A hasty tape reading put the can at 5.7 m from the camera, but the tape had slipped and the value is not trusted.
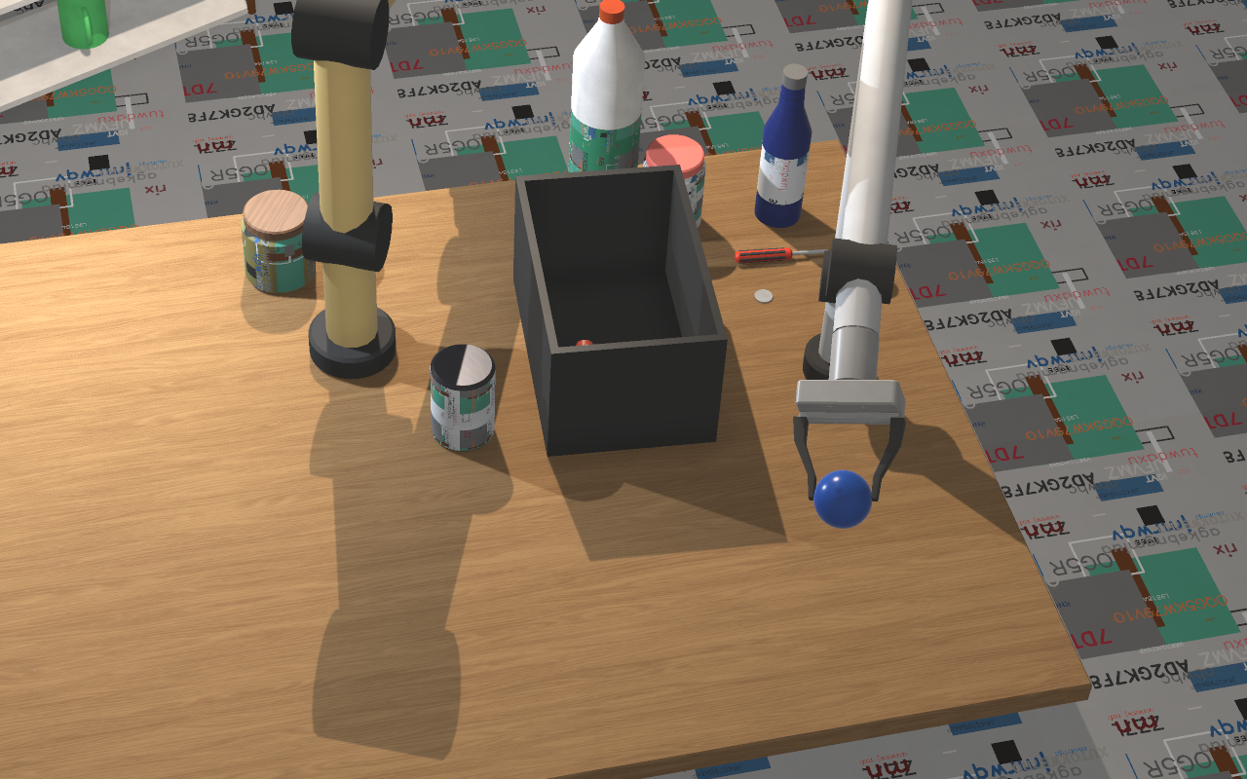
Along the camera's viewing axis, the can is 2.75 m out.
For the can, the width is 0.07 m.
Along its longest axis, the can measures 0.13 m.
